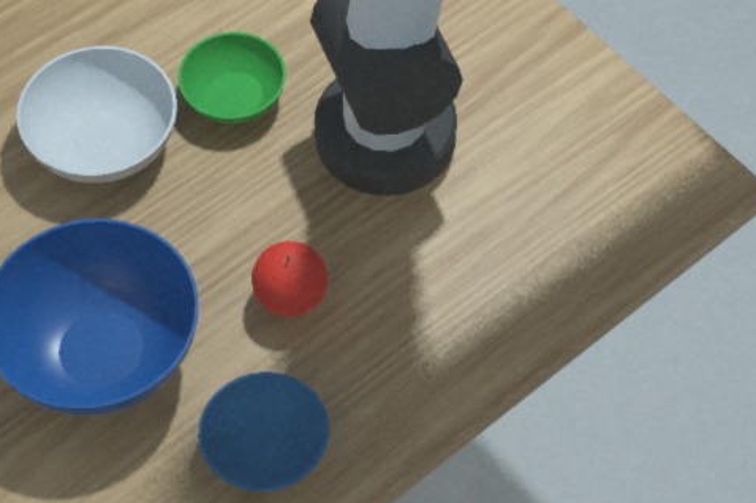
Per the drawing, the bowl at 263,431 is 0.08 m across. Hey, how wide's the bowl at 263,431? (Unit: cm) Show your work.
Actual span ≈ 8.0 cm (as stated)
There's nothing to calculate: the width is 8.0 cm.
